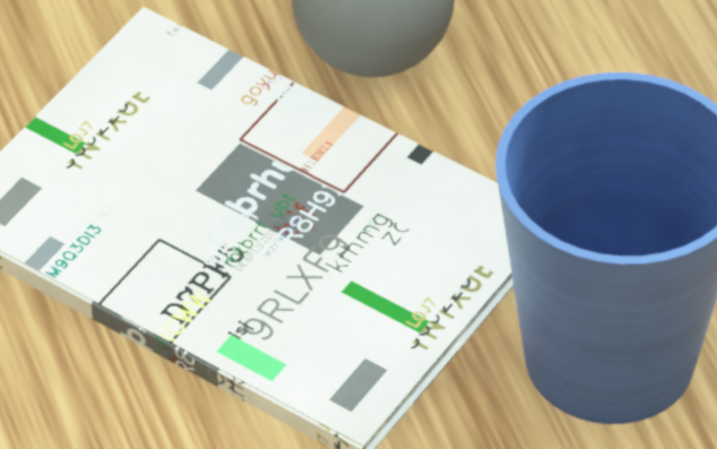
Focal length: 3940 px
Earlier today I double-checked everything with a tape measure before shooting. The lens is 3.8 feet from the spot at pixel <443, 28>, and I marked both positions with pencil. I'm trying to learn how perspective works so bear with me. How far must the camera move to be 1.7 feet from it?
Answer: It works out to 2.1 feet.
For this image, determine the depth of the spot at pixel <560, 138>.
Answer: Relative to the camera, the spot at pixel <560, 138> sits at a depth of 3.5 feet.
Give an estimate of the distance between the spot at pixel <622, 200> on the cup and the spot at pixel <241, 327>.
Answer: Taking depth into account, the spot at pixel <622, 200> on the cup and the spot at pixel <241, 327> are 0.4 feet apart.
